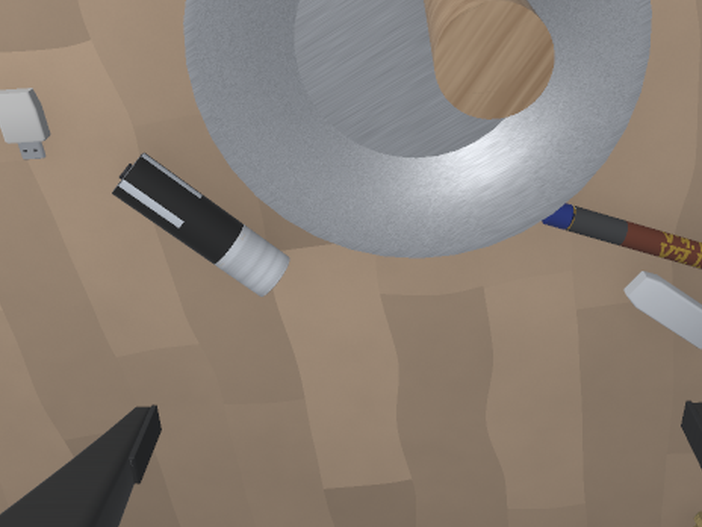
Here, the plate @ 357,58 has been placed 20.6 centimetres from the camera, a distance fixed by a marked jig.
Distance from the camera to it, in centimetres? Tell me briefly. The plate @ 357,58 is at a depth of 20.6 cm.
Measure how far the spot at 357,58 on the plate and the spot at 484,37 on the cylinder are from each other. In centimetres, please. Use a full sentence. From the spot at 357,58 on the plate to the spot at 484,37 on the cylinder it is 7.1 cm.
